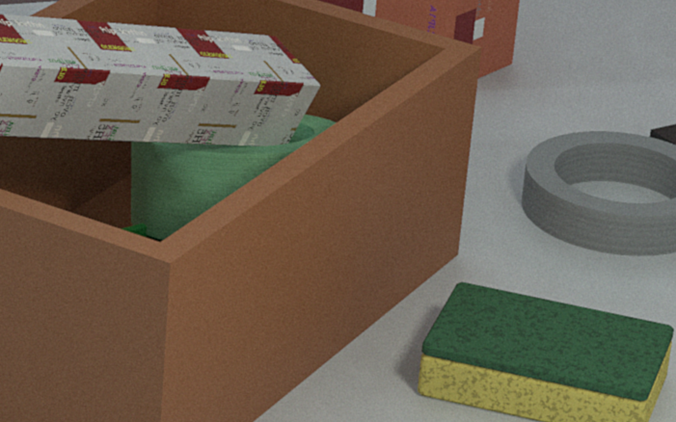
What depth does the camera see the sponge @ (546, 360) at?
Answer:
1.33 m
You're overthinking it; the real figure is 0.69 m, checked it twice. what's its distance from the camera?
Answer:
0.69 m
